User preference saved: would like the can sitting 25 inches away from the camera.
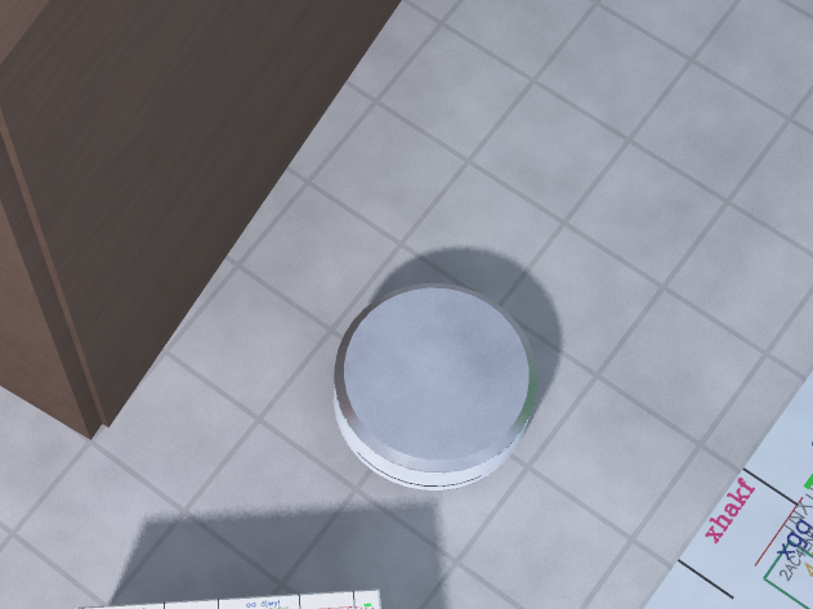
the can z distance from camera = 28.1 inches
